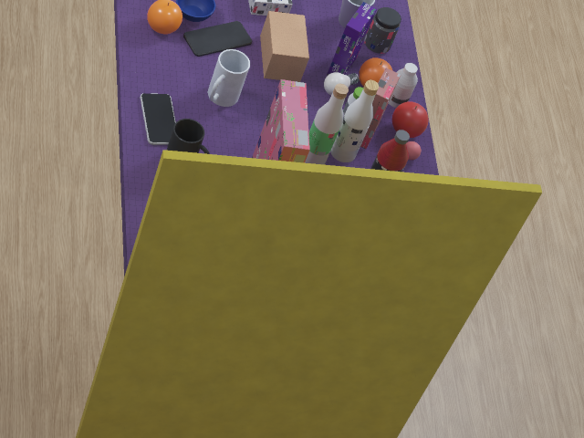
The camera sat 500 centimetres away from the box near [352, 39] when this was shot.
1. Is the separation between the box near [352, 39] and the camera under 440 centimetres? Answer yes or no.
No.
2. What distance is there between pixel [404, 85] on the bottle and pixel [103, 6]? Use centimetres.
205 centimetres.
